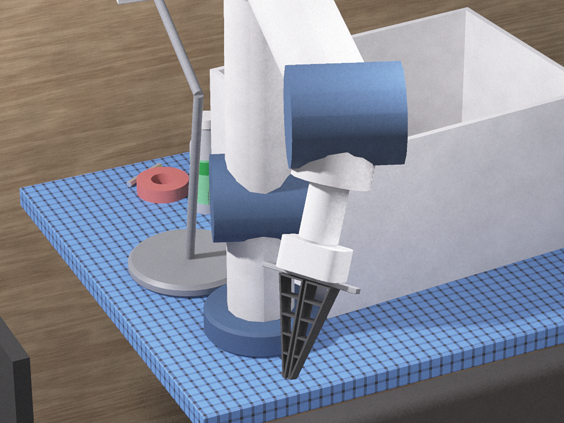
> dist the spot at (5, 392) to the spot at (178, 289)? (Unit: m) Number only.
0.4
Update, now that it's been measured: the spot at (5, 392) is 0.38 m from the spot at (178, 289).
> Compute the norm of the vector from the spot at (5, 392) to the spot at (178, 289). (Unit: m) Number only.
0.38
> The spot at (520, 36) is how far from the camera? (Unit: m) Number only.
3.72
